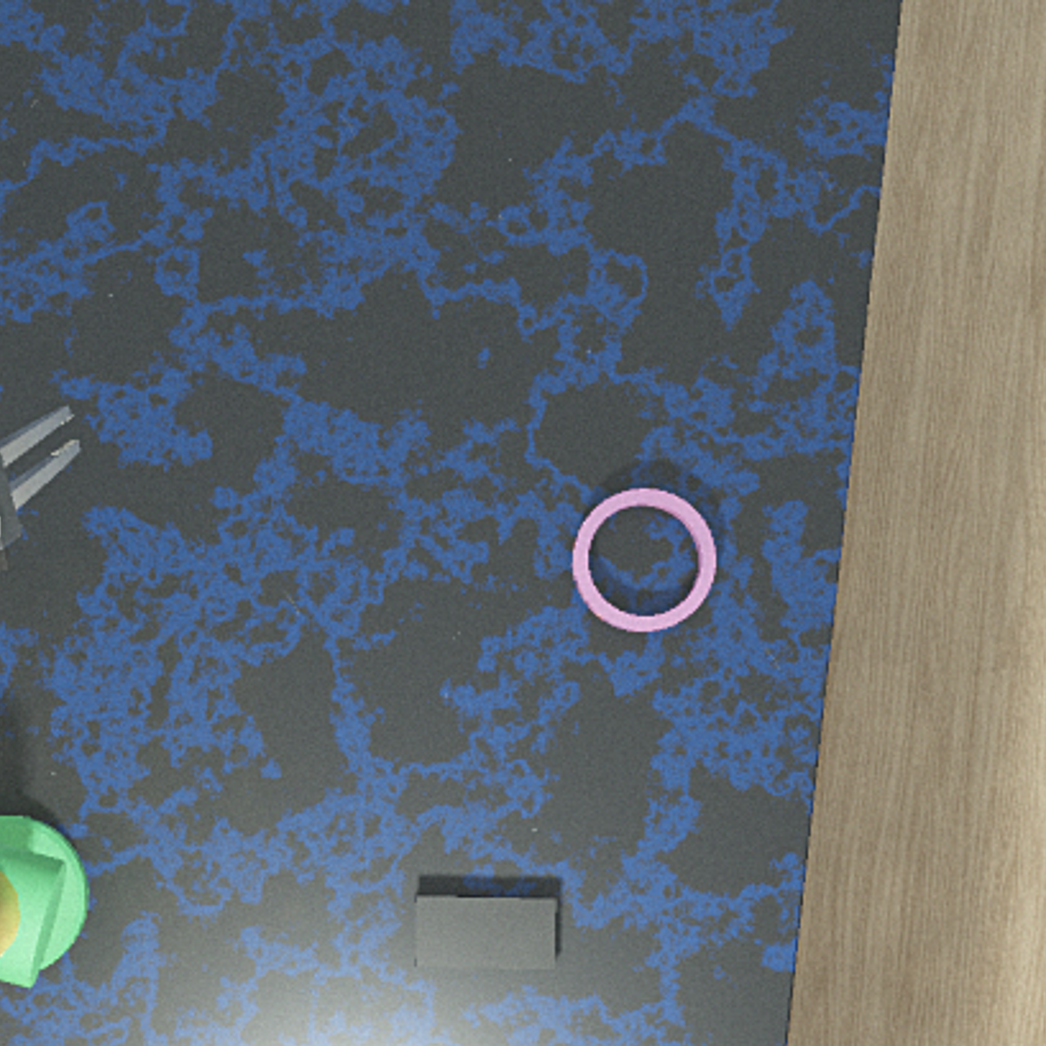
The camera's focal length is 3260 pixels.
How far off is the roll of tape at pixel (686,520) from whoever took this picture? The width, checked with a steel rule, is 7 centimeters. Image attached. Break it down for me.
Physical size ≈ 7.0 cm, as given
Endpoints: (574, 560), (714, 560)
Size in the image = 714 - 574 = 140 px
Distance = focal length × physical size / size in the image = 3260 × 7.0 / 140 = 163.0 cm
